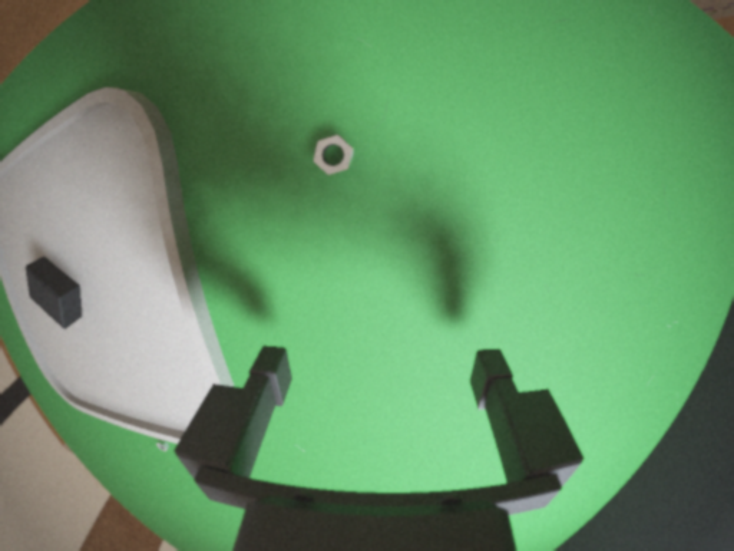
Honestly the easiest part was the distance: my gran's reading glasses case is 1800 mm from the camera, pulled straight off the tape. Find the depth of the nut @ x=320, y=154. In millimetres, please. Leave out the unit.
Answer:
104
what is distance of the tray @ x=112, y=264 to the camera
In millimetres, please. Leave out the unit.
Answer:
129
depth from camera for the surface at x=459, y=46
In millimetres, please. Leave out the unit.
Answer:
91
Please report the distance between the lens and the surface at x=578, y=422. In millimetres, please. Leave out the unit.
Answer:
164
